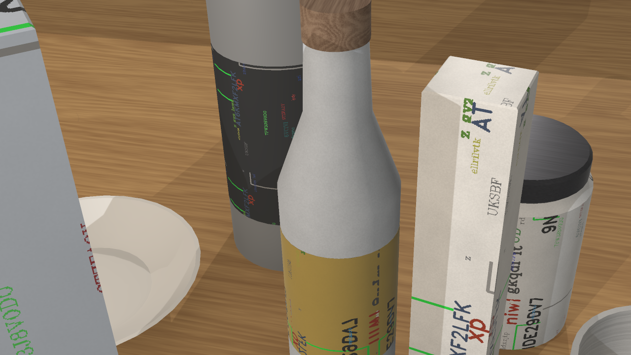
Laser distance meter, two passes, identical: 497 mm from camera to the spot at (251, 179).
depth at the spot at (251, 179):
497 mm
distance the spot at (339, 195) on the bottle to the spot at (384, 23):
553 mm
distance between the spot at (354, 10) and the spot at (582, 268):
296 mm
